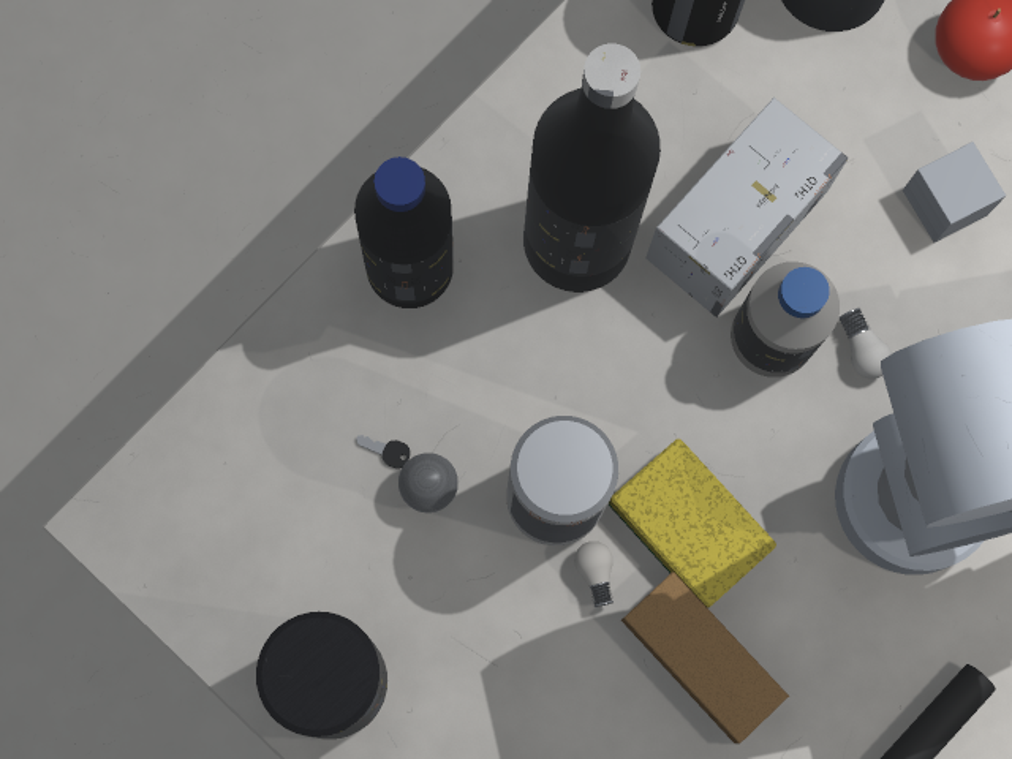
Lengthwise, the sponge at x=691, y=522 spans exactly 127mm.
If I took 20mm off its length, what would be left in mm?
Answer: 107
